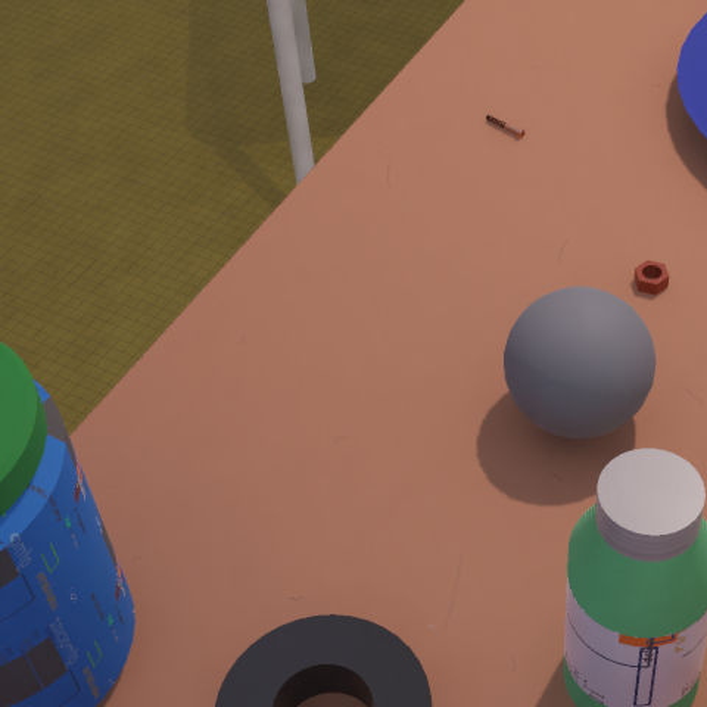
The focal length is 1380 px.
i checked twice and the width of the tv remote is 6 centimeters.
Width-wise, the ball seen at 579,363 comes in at 5.5 centimeters.
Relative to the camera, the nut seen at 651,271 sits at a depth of 58.2 centimeters.
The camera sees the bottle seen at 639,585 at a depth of 38.9 centimeters.
